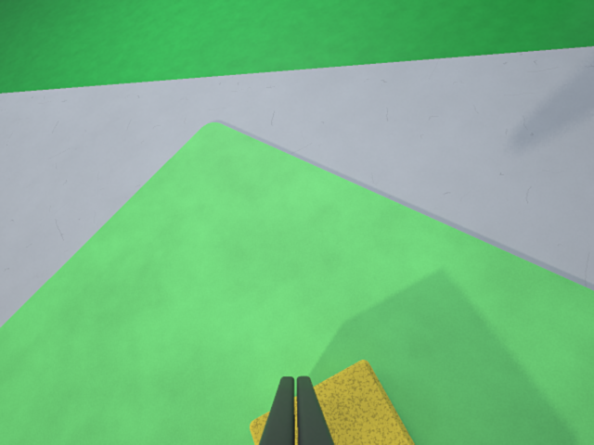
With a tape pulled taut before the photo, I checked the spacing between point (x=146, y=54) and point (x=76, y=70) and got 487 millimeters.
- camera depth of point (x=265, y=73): 529 millimeters
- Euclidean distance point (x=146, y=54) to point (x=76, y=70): 487 millimeters
